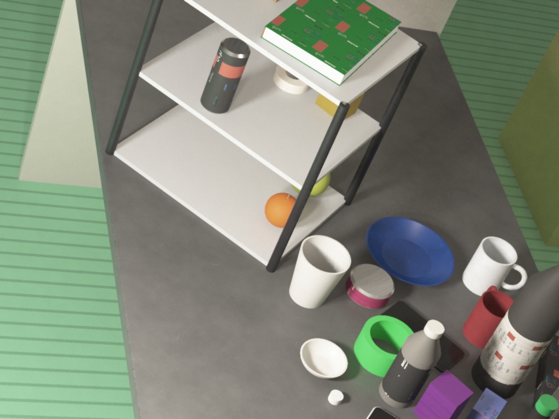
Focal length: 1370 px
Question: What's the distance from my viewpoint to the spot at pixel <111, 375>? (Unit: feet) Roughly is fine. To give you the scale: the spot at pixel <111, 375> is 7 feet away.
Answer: 7

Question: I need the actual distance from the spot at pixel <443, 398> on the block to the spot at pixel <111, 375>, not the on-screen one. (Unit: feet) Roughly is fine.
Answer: 2

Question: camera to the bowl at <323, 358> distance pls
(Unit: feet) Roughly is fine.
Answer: 6

